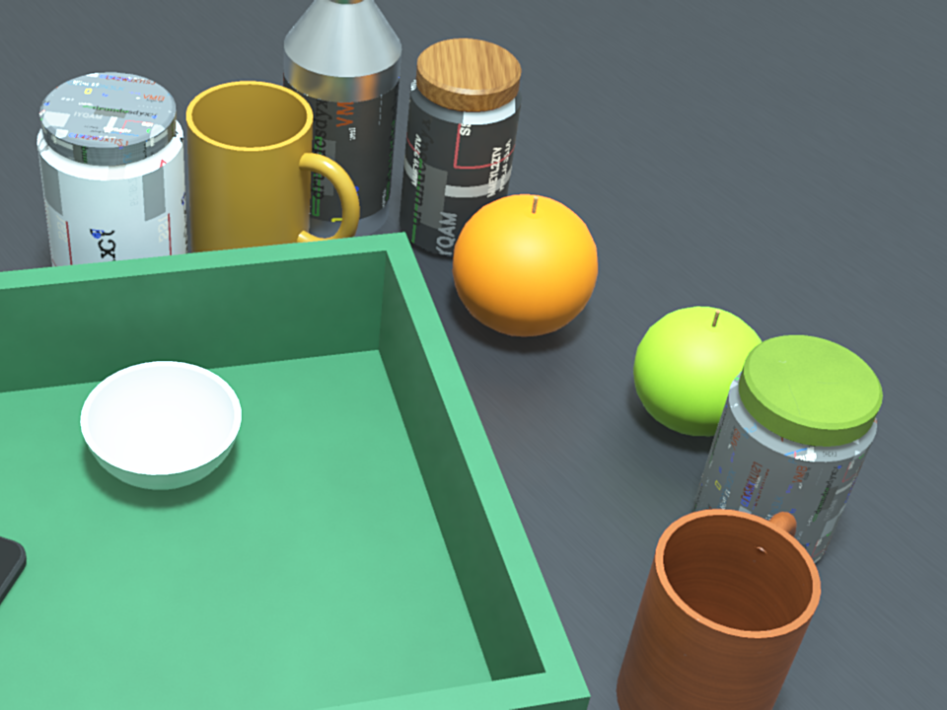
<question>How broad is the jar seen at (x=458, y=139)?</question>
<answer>That'd be about 64 millimetres.</answer>
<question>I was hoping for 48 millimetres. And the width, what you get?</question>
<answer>Something like 64 millimetres.</answer>
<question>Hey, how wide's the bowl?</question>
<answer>Probably around 79 millimetres.</answer>
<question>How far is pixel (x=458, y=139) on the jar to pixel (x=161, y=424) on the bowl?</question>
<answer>Looks like 236 millimetres.</answer>
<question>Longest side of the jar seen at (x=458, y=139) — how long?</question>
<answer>About 130 millimetres.</answer>
